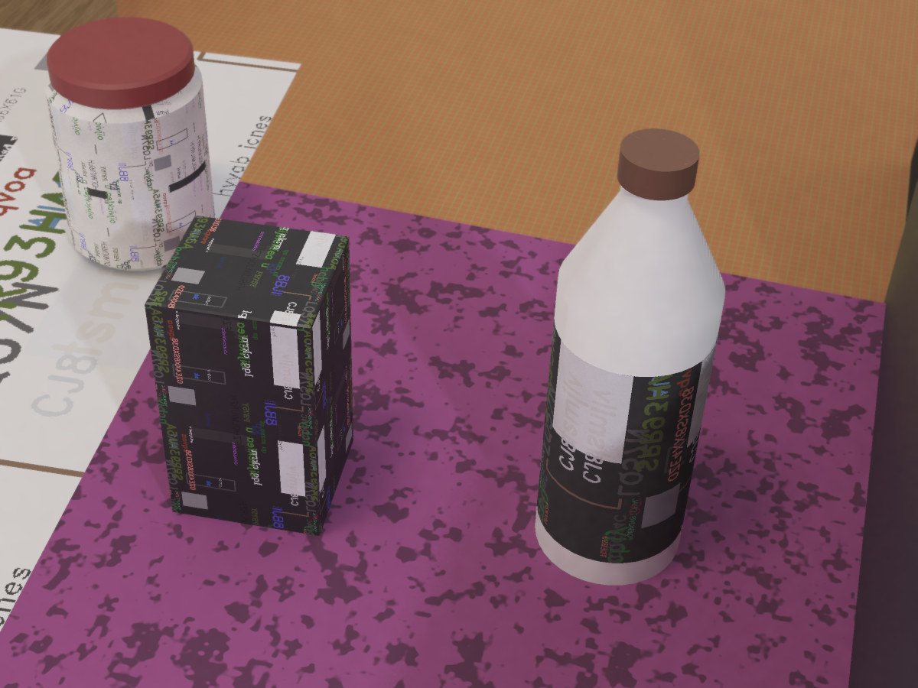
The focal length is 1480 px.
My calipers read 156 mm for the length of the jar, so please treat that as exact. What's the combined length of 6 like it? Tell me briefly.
It works out to 936 mm.
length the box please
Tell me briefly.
159 mm end to end.
